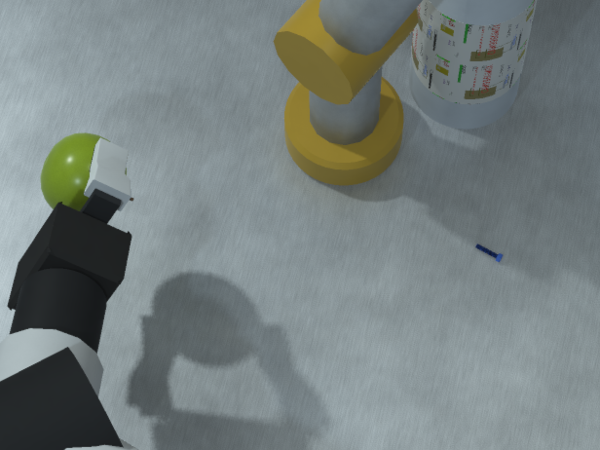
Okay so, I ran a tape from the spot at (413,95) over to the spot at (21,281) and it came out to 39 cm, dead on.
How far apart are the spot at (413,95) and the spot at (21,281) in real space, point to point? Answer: 39 cm
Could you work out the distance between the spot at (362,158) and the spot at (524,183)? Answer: 13.2 cm
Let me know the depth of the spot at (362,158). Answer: 132.9 cm
